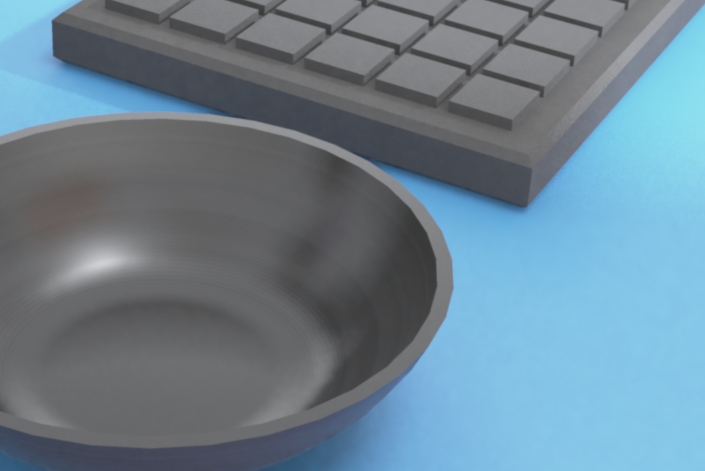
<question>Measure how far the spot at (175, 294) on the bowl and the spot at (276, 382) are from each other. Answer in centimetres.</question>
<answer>The vector from the spot at (175, 294) on the bowl to the spot at (276, 382) has a length of 3.5 centimetres.</answer>
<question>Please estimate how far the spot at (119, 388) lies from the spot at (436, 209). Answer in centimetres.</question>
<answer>Straight-line distance, the spot at (119, 388) to the spot at (436, 209): 9.8 centimetres.</answer>
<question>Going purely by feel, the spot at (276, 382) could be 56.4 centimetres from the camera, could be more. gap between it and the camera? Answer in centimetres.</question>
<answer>The distance from the camera to the spot at (276, 382) is 33.3 centimetres.</answer>
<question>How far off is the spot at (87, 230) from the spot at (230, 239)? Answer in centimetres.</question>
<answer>Measured point to point, the spot at (230, 239) and the spot at (87, 230) are 2.9 centimetres apart.</answer>
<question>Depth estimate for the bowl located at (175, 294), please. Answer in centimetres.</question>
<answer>The bowl located at (175, 294) sits 35.5 centimetres from the camera.</answer>
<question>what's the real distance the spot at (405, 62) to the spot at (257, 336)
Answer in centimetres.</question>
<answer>In the real scene, the spot at (405, 62) and the spot at (257, 336) are separated by 10 centimetres, point to point.</answer>
